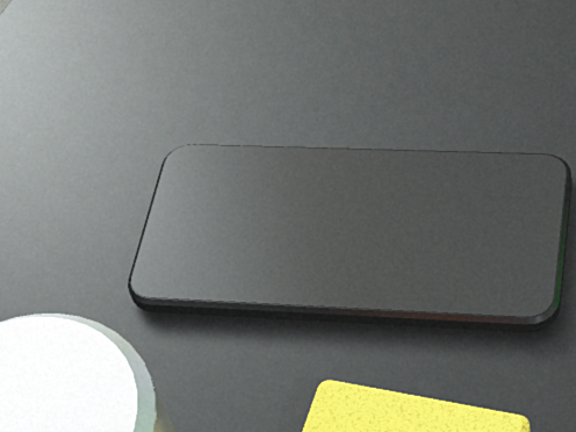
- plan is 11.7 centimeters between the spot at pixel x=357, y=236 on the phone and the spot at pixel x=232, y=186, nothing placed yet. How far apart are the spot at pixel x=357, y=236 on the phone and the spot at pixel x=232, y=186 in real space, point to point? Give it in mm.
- My estimate is 55 millimeters.
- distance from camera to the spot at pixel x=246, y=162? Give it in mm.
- Around 612 millimeters.
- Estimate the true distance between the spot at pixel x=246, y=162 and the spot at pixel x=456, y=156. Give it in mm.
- Around 79 millimeters.
